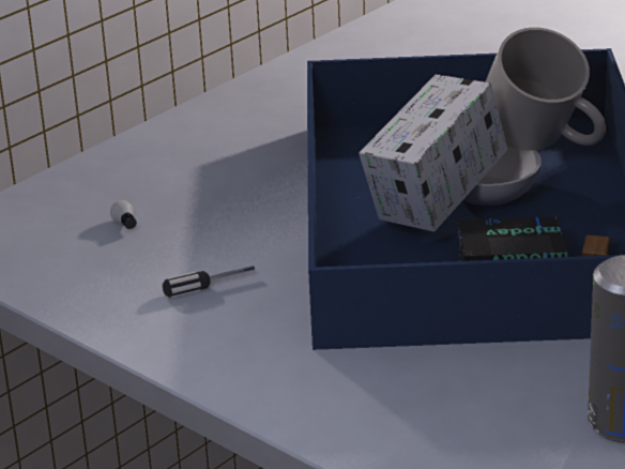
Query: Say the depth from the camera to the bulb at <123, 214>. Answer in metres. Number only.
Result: 1.6
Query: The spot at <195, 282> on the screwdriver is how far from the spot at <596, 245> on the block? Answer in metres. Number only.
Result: 0.35
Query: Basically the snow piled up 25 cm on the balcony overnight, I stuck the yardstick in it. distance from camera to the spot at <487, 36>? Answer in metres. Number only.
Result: 1.95
